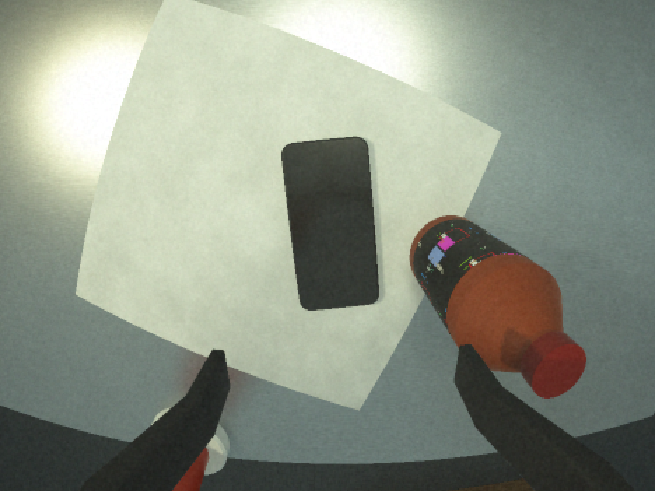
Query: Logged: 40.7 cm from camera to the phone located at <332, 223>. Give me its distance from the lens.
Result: 40.7 cm
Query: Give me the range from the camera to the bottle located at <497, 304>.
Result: approx. 24.4 cm
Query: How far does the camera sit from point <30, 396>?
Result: approx. 49.7 cm
